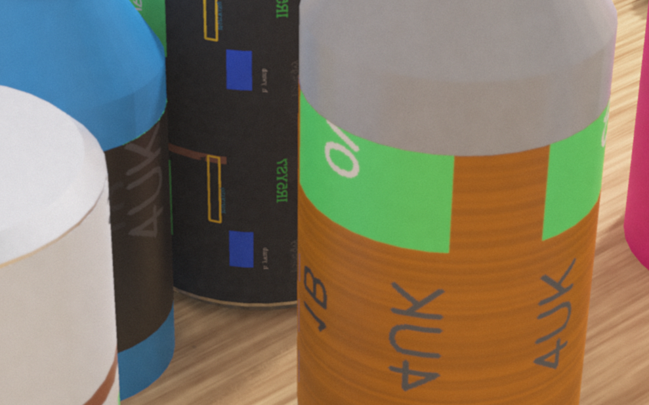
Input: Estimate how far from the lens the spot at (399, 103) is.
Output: around 38.6 centimeters
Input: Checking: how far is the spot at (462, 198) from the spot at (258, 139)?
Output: around 10.4 centimeters
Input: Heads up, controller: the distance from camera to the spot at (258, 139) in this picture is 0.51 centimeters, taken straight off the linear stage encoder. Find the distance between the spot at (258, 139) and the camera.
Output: About 48.7 centimeters, going by the photo. Is 0.51 centimeters a typo?
